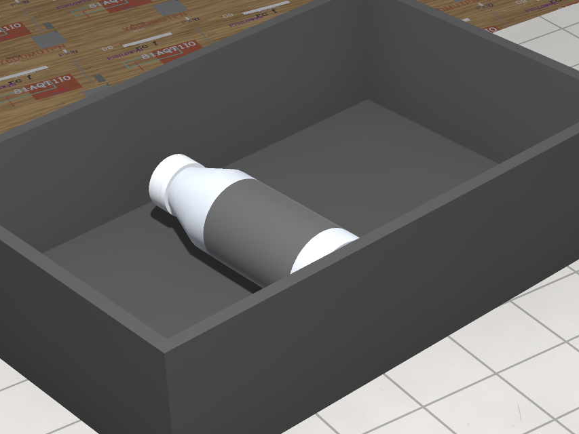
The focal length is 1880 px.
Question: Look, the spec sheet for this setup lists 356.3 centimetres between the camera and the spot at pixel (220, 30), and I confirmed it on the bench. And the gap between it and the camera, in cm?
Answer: 356.3 centimetres

